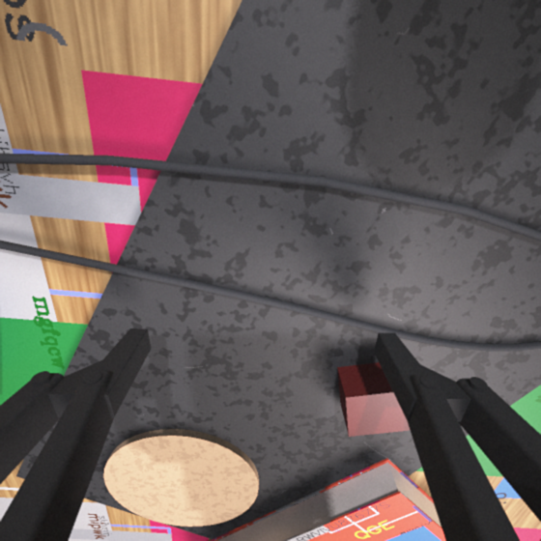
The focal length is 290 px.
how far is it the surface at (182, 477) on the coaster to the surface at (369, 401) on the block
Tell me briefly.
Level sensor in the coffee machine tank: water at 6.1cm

Close to 12.6cm.

